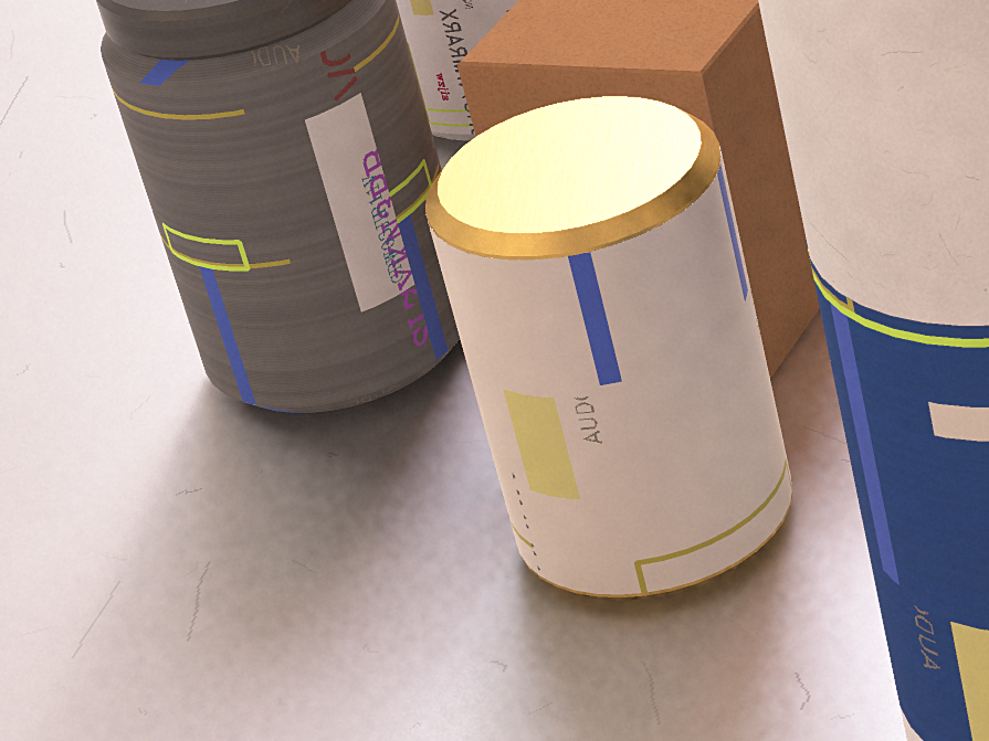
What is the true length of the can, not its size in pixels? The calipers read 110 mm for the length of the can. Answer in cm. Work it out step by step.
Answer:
Physical span ≈ 11.0 cm, as given
No estimate is needed, so the answer is 11.0 cm.
